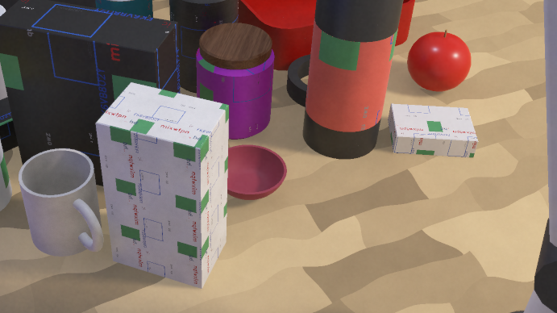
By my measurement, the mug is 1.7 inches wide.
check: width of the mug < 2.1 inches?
yes
